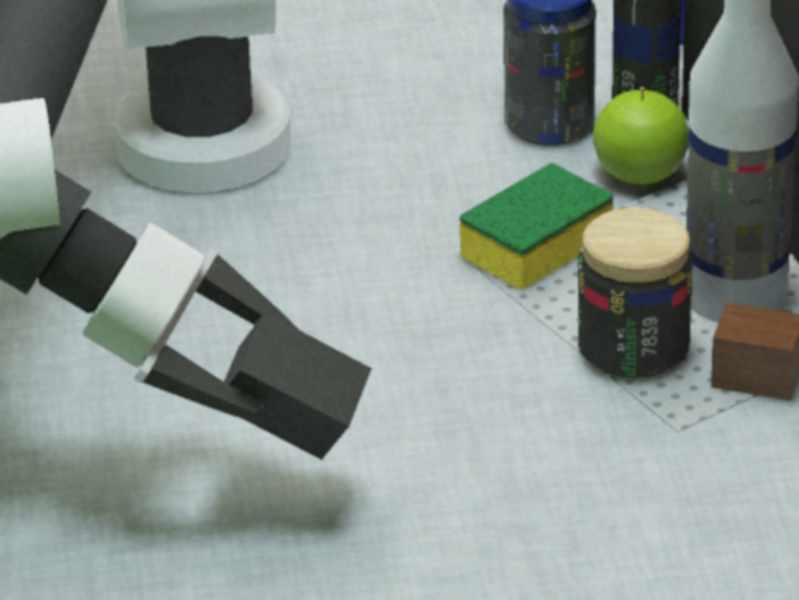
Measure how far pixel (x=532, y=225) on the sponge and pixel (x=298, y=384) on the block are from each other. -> 0.33 m.
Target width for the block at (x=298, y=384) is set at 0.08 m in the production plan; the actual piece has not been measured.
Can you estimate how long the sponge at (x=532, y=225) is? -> 0.11 m.
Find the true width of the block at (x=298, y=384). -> 0.09 m.
